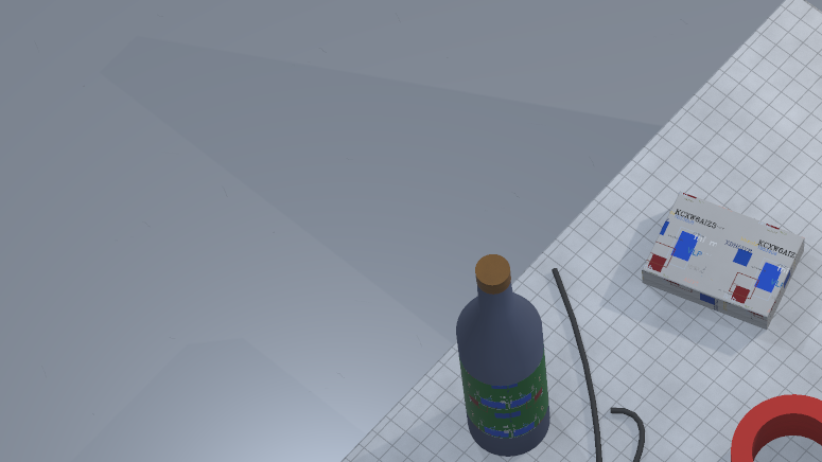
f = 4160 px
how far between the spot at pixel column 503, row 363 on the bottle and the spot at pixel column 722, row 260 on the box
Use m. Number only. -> 0.31
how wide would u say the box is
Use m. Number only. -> 0.13
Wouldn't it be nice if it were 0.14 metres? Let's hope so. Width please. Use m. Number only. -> 0.13
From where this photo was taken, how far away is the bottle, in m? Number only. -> 3.64
